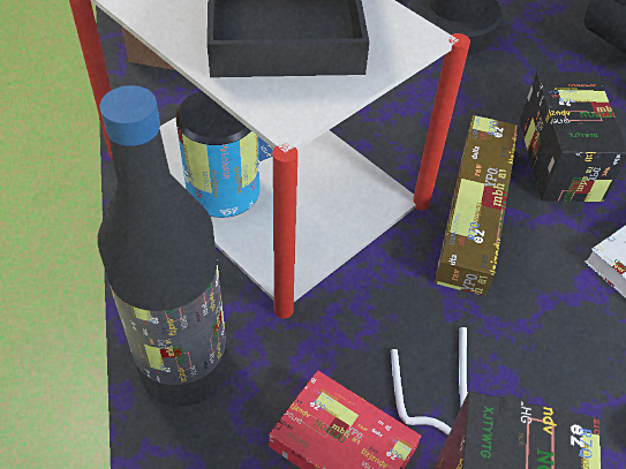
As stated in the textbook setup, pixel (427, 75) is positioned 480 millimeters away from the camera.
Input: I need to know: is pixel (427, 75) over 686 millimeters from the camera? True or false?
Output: False
